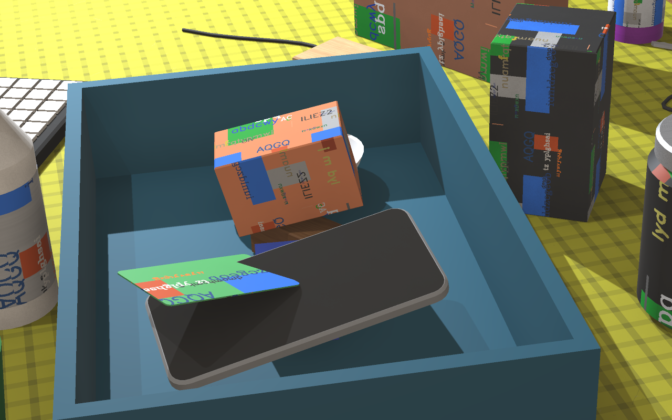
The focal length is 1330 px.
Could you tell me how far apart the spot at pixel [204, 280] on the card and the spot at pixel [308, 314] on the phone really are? about 59 mm
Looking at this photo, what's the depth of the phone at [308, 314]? about 718 mm
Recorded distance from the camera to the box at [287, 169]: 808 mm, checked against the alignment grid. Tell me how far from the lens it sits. 808 mm
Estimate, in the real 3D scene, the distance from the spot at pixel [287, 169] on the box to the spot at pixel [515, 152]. about 165 mm
